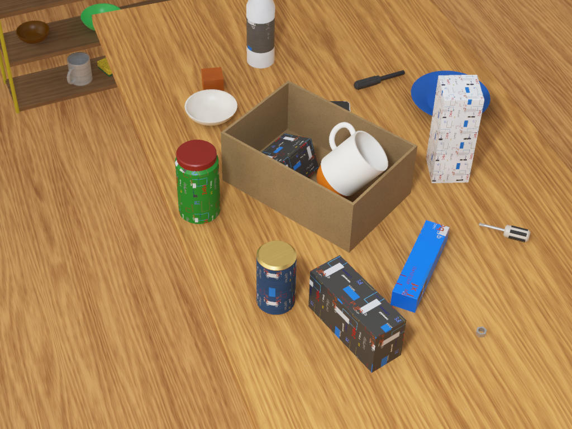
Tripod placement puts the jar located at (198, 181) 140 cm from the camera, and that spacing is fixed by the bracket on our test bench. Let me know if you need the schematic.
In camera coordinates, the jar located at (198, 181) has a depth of 140 cm.
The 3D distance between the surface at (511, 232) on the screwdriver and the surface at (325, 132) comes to 31 cm.
